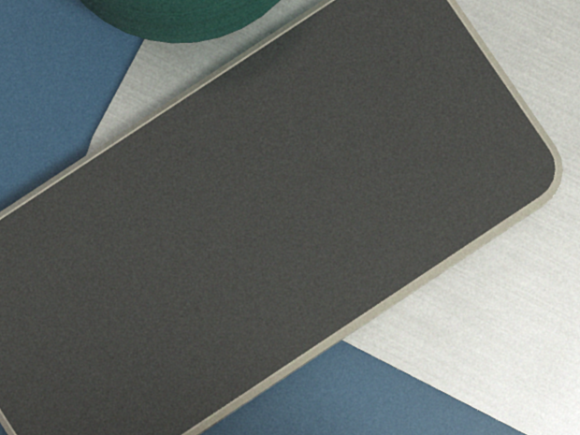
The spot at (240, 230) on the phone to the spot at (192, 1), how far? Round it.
About 6 cm, straight-line.

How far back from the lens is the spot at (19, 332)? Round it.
The spot at (19, 332) sits about 54 cm away.

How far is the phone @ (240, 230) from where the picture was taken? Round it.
Close to 54 cm.

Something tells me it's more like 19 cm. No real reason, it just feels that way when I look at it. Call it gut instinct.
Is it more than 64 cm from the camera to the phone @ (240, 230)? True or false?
False

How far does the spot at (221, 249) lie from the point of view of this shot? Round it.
54 cm, roughly.

